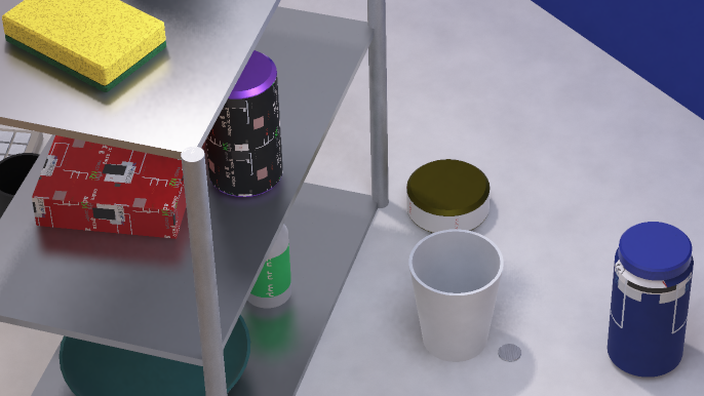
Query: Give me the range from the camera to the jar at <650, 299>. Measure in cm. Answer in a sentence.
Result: I'd estimate 198 cm.
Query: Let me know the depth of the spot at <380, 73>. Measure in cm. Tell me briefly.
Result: Looks like 211 cm.
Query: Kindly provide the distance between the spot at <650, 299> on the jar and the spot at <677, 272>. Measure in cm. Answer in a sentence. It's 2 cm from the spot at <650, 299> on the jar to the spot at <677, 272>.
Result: I get 2 cm.
